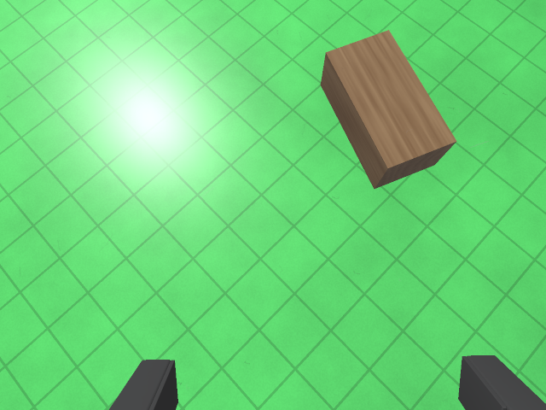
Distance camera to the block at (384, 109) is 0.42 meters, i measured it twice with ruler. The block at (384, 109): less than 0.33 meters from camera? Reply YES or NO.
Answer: NO
